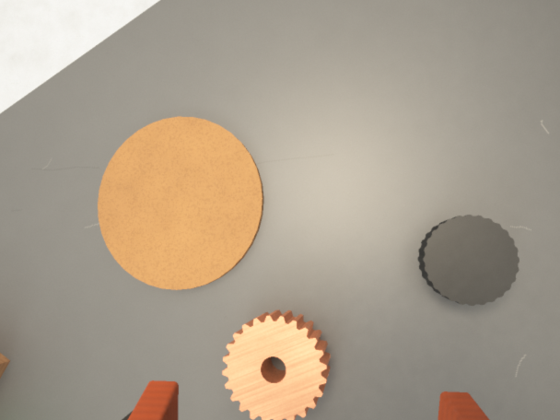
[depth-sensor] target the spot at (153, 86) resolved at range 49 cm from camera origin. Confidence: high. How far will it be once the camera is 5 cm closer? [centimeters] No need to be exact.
44
